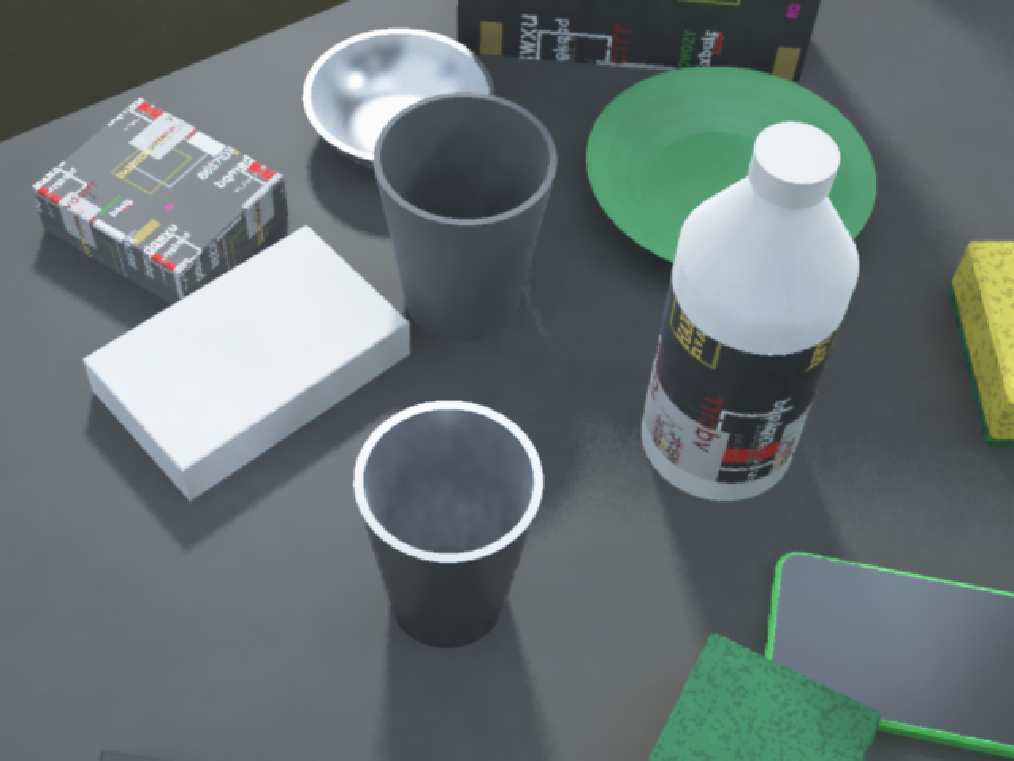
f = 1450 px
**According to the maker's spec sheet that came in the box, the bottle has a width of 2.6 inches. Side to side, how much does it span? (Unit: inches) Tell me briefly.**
2.6 inches

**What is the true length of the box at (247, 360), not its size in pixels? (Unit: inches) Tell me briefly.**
It's 4.9 inches long.

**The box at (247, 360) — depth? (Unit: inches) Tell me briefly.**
The depth is 25.1 inches.

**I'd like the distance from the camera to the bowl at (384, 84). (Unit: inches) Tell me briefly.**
That's 30.3 inches.

